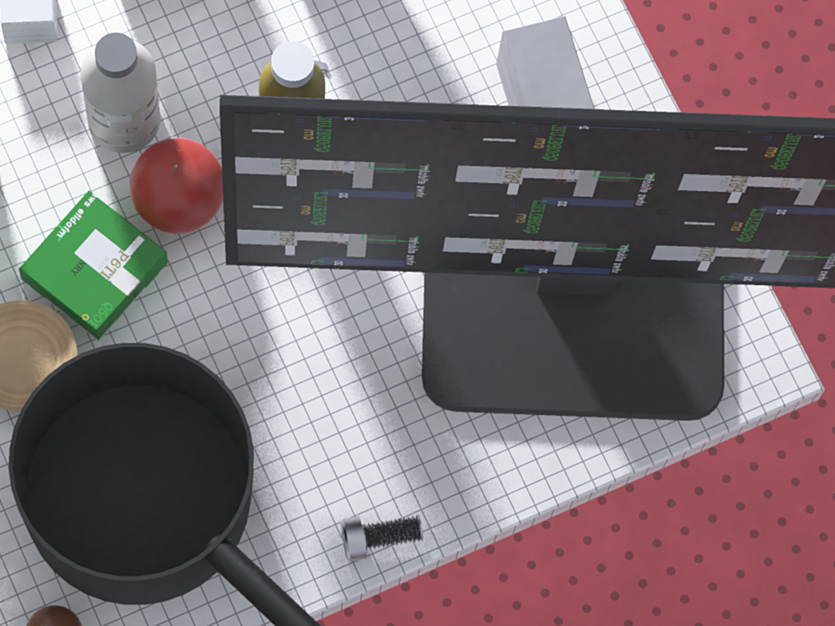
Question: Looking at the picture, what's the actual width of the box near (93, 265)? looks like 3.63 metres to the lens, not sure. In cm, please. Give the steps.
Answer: Distance from the camera: about 221.0 cm
Edges: (53, 229), (134, 300)
Apparent size = sqrt((134 - 53)^2 + (300 - 229)^2) = 108 px
Focal length: about 3030 px
Actual size = distance from the camera * apparent size / focal length = 221.0 * 108 / 3030 = 7.9 cm
